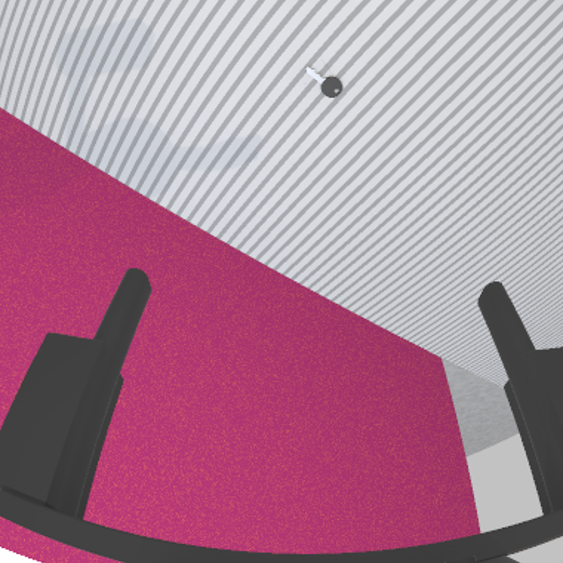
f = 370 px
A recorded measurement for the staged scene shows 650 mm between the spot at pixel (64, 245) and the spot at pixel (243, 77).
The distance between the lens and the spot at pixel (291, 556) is 67 mm.
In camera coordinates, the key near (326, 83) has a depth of 357 mm.
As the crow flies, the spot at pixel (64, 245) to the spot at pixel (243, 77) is 650 mm.
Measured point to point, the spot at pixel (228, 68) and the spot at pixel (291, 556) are 410 mm apart.
